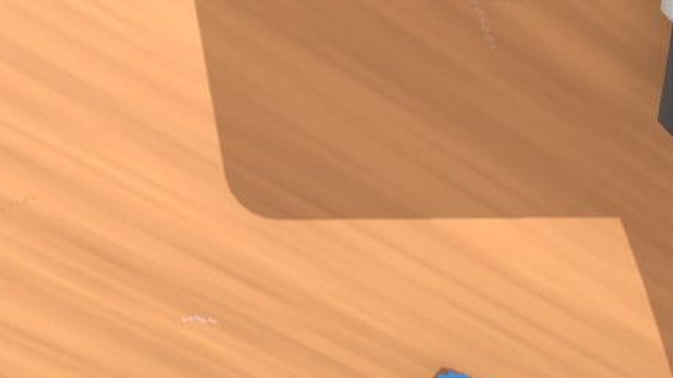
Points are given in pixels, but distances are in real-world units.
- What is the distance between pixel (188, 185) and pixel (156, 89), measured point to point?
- The distance is about 1.2 cm.
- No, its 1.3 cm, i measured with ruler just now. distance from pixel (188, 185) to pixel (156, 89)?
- You said it's 1.3 cm.
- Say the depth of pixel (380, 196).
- 10.9 cm.
